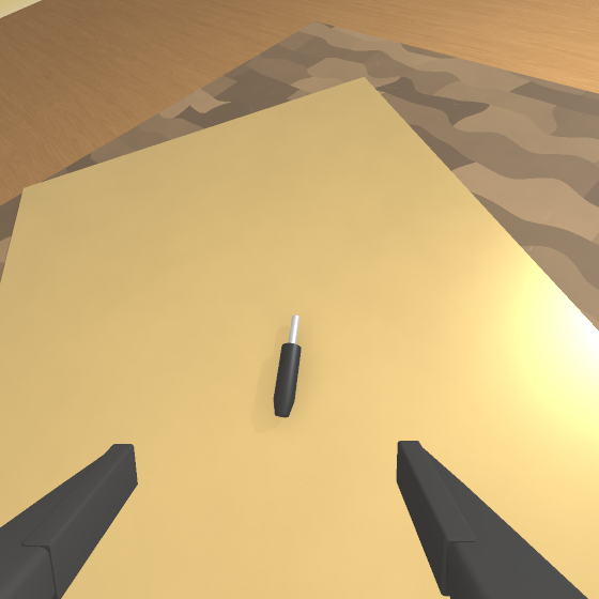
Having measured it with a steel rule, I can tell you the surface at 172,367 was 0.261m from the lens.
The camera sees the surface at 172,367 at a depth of 0.261m.
